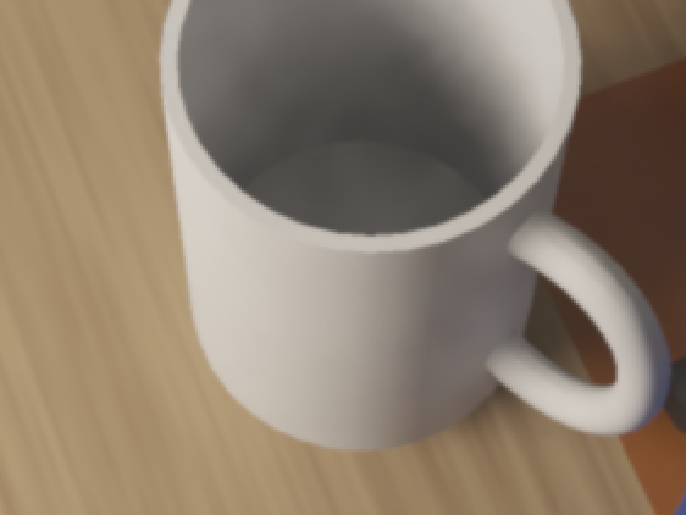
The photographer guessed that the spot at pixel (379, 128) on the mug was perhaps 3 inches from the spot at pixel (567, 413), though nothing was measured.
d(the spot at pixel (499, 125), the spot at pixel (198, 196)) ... 3.6 inches
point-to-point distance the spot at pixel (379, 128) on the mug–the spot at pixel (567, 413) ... 3.4 inches
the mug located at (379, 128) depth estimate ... 21.1 inches
